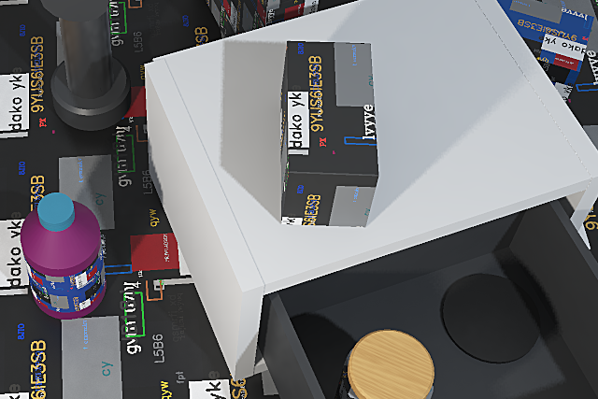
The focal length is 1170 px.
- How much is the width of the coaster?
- Somewhere near 0.084 meters.
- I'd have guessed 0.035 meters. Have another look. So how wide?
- It's about 0.084 meters across.
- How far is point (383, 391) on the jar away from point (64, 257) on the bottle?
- It comes to 0.283 meters.
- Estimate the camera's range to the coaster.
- About 1.037 meters from the camera.
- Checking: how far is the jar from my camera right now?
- 0.896 meters or so.
